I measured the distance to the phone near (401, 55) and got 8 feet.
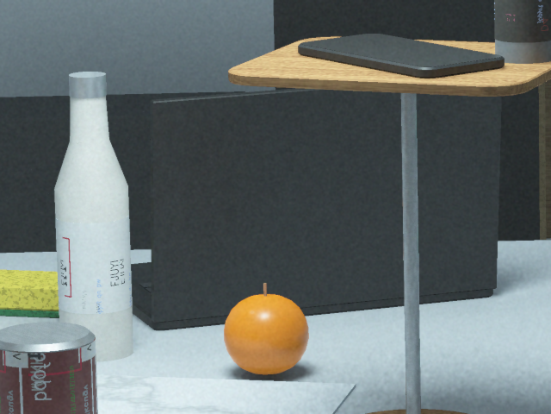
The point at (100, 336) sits 9 feet from the camera.
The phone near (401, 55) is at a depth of 8 feet.
